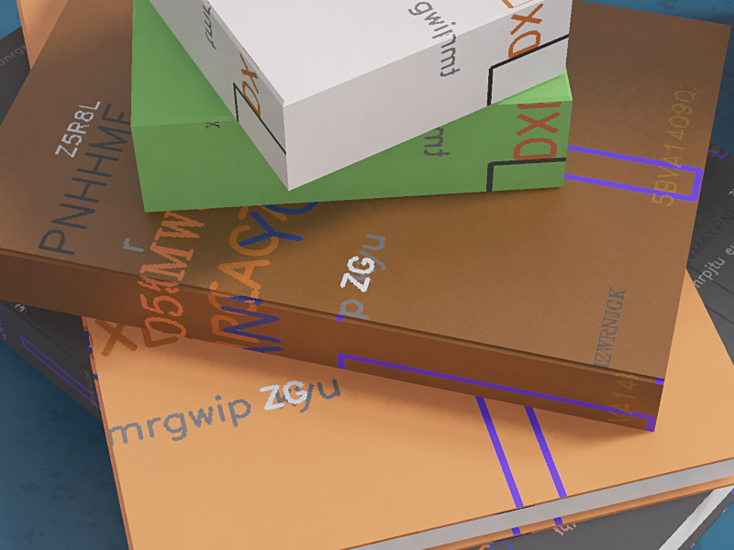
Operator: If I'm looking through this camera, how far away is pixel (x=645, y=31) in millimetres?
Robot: It's 472 millimetres away.
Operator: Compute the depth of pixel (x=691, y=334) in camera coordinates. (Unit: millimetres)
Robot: Estimated at 434 millimetres.
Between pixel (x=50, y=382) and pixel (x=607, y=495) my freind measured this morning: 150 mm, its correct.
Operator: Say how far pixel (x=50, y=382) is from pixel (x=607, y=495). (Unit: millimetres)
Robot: Straight line: 150 millimetres.
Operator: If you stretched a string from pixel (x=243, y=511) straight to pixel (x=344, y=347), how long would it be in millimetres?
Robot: I get 46 millimetres.
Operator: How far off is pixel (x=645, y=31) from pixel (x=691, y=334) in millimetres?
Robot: It comes to 87 millimetres.
